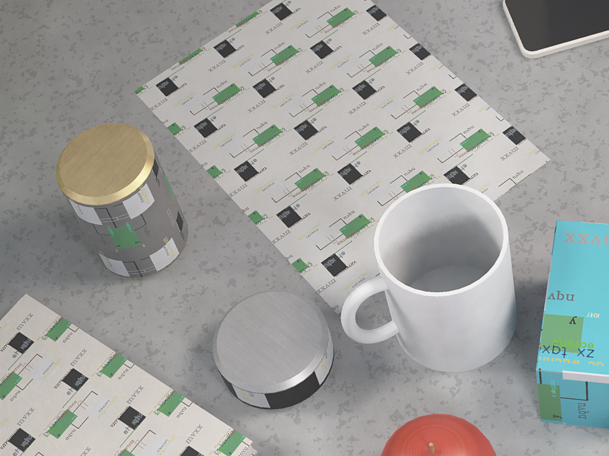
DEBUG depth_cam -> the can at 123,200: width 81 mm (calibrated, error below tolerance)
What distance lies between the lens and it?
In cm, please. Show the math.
Real size ≈ 8.1 cm (from the question)
Opposite edges: (79, 222), (167, 179)
Size in pixels = √((167 - 79)² + (222 - 179)²) = 98 px
Focal length ≈ 1430 px
Depth = focal length · real size / size in pixels = 1430 · 8.1 / 98 = 118.2 cm
